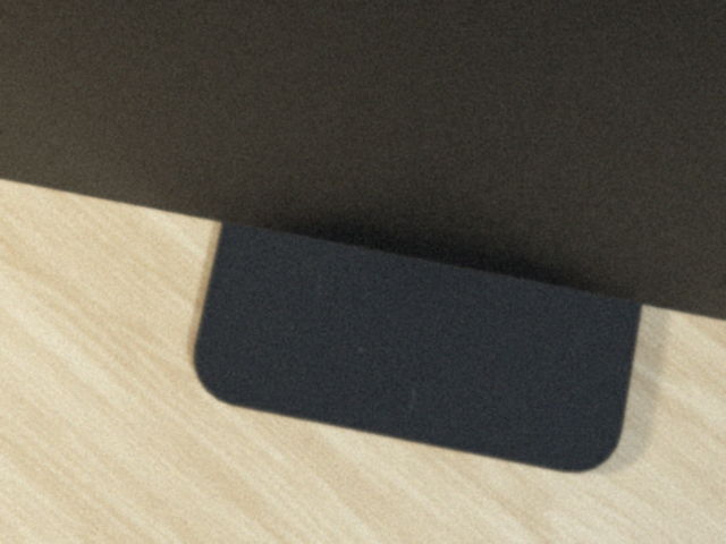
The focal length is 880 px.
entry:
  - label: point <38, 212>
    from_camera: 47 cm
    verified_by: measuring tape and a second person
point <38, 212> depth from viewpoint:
47 cm
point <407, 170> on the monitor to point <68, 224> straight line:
29 cm
